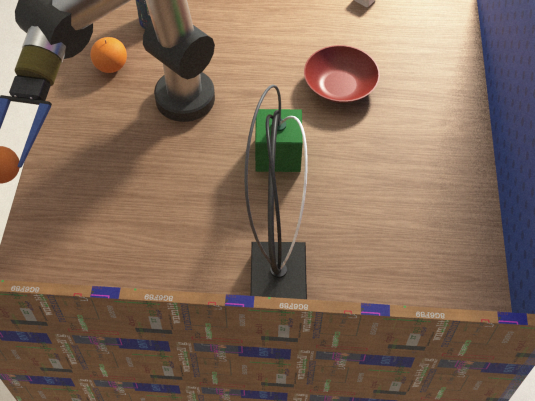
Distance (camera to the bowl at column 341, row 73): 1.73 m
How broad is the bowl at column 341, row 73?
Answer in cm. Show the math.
Distance ≈ 173.0 cm (as stated)
Opposite edges: (304, 73), (379, 73)
Span in the image = 379 - 304 = 75 px
Focal length ≈ 800 px
True span = distance · span in the image / focal length = 173.0 · 75 / 800 = 16.2 cm
